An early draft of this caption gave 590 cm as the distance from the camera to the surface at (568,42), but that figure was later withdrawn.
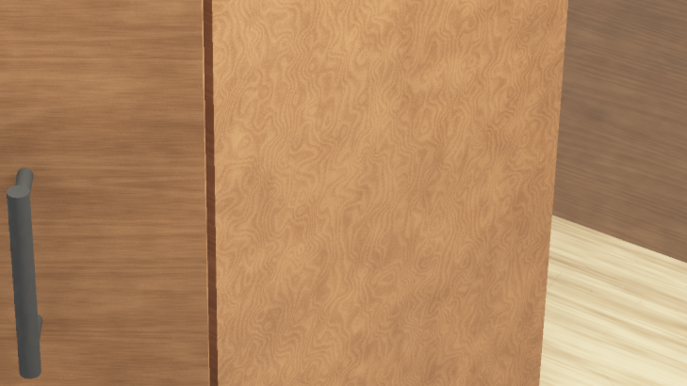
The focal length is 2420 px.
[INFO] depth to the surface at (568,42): 366.9 cm.
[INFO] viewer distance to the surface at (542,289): 149.1 cm.
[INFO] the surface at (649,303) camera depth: 165.7 cm.
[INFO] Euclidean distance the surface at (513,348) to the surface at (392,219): 20.1 cm.
